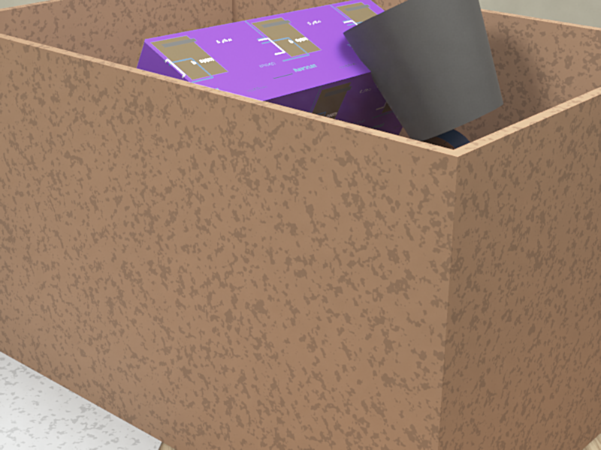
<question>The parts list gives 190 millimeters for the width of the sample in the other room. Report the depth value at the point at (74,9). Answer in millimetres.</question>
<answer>732</answer>
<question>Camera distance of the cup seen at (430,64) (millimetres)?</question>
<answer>617</answer>
